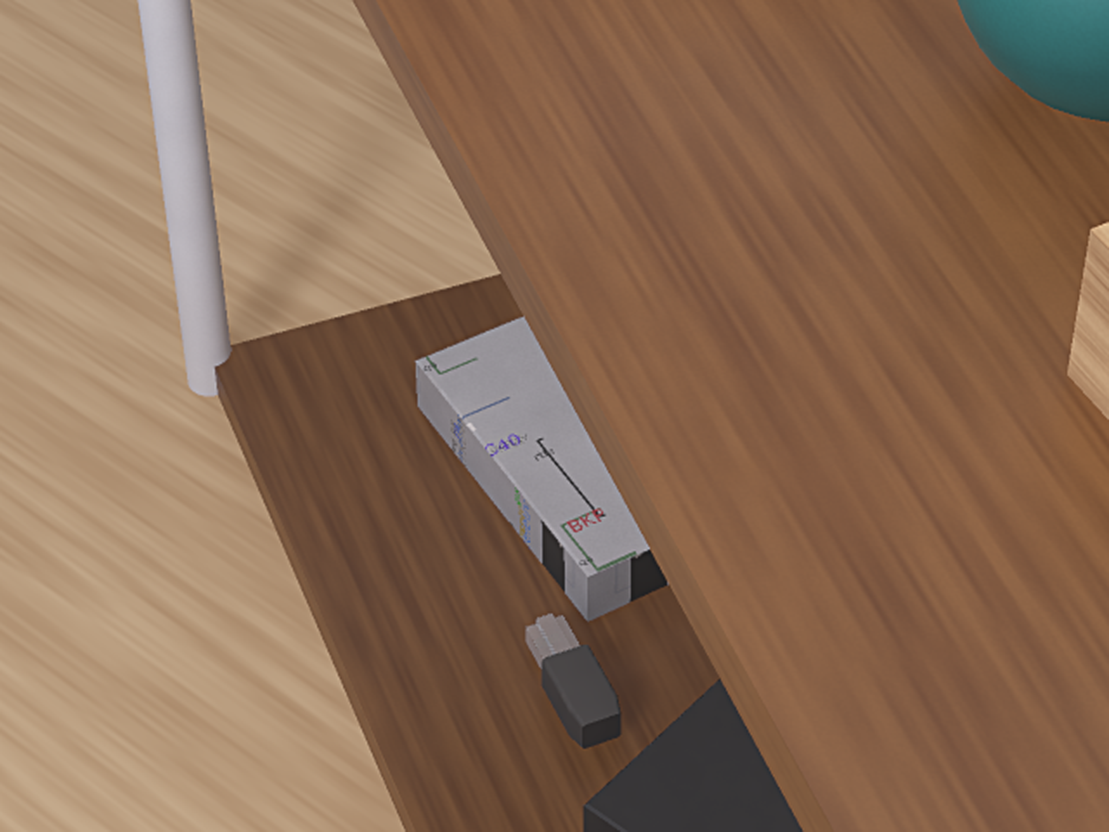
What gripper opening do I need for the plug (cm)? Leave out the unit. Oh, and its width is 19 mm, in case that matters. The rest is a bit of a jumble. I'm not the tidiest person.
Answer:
1.9
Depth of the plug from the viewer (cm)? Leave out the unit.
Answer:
94.9
